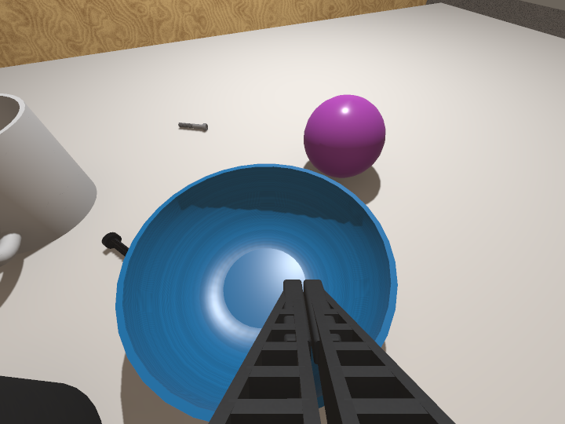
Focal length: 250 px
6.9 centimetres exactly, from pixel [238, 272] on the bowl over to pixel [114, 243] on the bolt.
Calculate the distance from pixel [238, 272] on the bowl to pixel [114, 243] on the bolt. 6.9 centimetres
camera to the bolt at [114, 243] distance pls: 13.1 centimetres
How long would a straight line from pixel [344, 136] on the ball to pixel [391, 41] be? 29.7 centimetres
